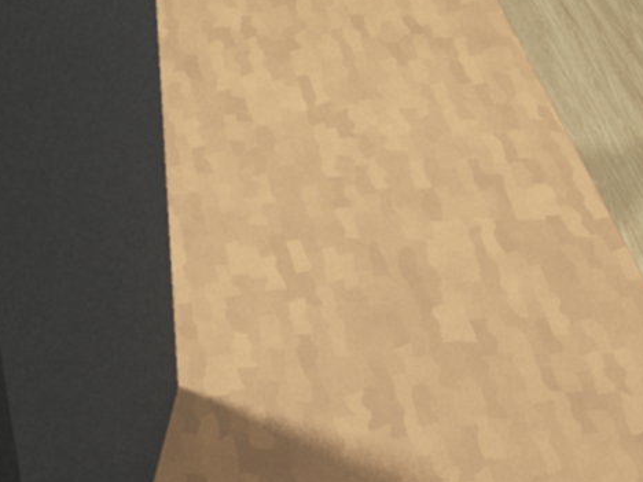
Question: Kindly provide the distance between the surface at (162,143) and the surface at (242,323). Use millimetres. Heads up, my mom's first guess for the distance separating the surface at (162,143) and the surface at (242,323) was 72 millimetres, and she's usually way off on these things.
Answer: about 216 millimetres

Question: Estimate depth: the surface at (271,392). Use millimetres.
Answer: about 1008 millimetres

